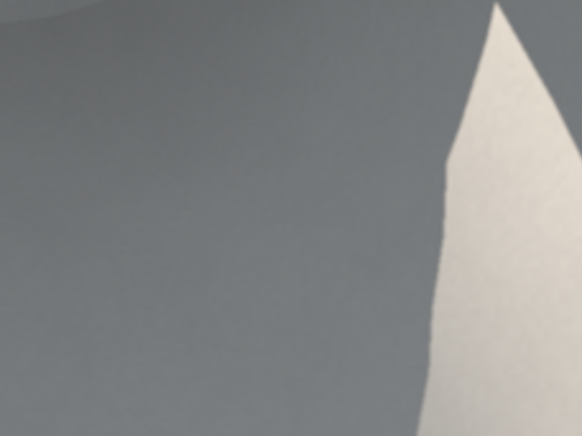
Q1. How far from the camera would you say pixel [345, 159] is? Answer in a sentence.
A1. Pixel [345, 159] has a depth from the camera of 3.5 inches.

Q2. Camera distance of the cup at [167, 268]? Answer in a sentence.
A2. The cup at [167, 268] sits 3.5 inches from the camera.

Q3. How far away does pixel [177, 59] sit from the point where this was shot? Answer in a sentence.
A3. The z-distance from the camera to pixel [177, 59] is 4.1 inches.

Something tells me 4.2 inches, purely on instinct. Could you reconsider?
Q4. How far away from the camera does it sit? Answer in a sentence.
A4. Pixel [177, 59] sits 4.1 inches from the camera.

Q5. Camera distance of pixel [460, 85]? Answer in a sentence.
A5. Pixel [460, 85] has a depth from the camera of 3.3 inches.

